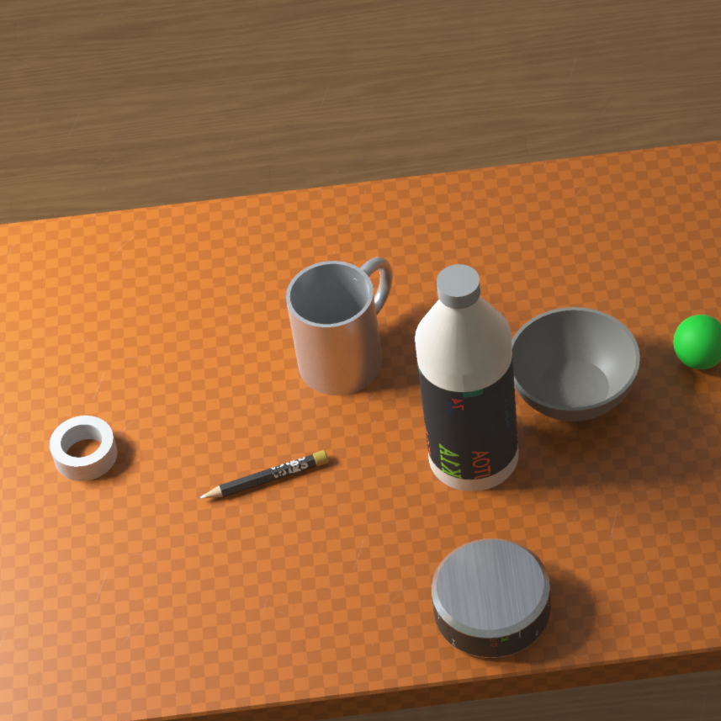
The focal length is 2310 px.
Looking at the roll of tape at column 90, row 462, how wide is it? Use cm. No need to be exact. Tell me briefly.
In reality, the roll of tape at column 90, row 462 is 5 cm wide.
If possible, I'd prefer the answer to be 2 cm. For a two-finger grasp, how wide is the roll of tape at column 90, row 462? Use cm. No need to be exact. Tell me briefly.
For the roll of tape at column 90, row 462, the width is 5 cm.
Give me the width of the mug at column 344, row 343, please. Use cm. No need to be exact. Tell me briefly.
Measured across, the mug at column 344, row 343 comes to 7 cm.
